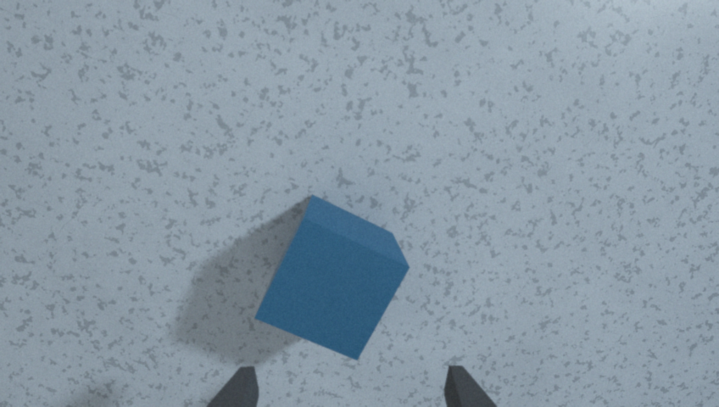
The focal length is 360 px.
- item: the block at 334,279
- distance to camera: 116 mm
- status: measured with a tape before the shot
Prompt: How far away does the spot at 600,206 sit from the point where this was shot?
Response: 157 mm

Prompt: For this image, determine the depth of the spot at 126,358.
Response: 159 mm

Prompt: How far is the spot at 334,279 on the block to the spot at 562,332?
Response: 124 mm

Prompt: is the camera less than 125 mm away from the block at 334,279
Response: yep

